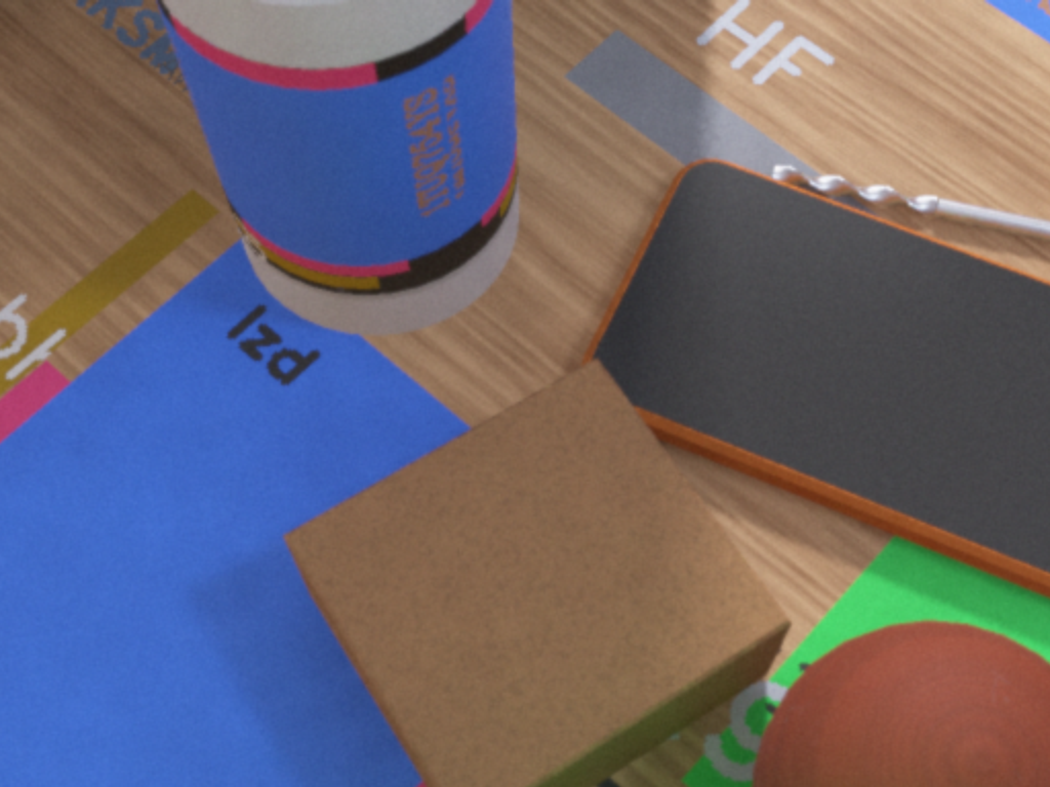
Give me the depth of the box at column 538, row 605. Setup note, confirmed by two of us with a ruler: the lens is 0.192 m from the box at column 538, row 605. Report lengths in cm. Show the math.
Depth = 19.2 cm (as stated)
There's nothing to calculate: the depth is 19.2 cm.
